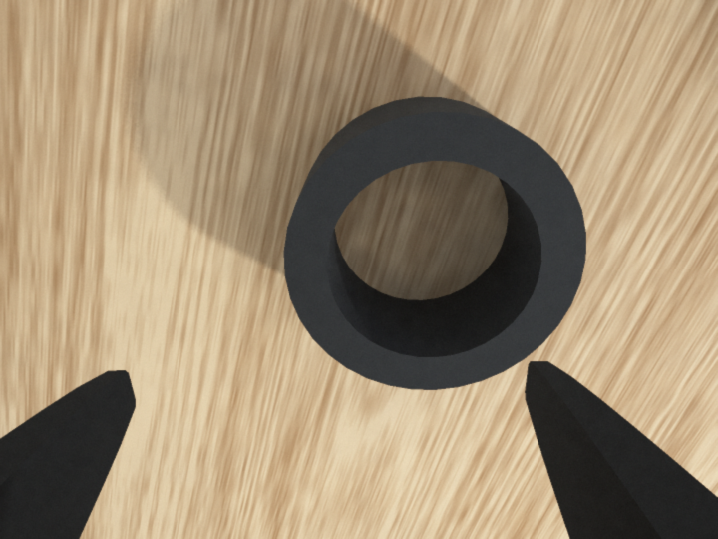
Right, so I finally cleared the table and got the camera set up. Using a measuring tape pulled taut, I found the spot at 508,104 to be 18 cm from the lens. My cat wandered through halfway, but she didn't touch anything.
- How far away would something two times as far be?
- That comes to 36 cm.
